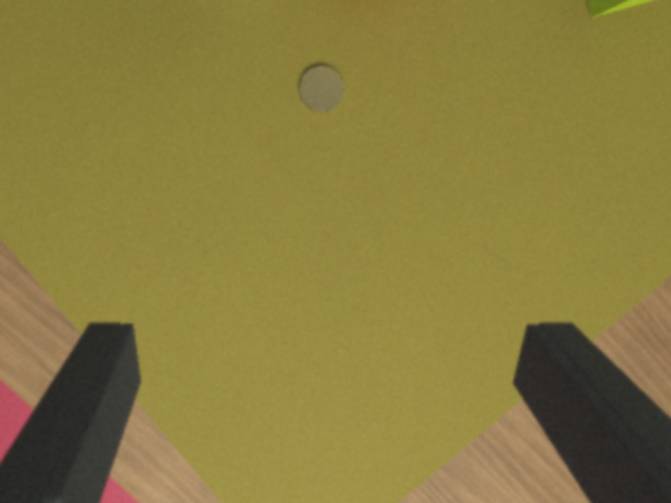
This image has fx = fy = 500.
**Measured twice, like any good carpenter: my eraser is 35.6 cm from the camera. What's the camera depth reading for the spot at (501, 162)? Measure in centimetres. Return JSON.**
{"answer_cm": 26.8}

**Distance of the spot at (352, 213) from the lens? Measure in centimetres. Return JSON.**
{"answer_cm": 24.9}

